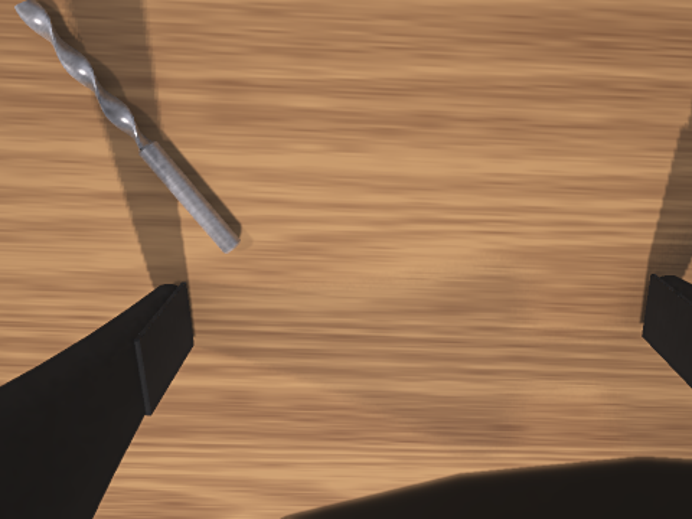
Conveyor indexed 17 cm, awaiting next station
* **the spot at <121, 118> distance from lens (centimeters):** 12
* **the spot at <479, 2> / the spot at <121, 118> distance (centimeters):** 7.4
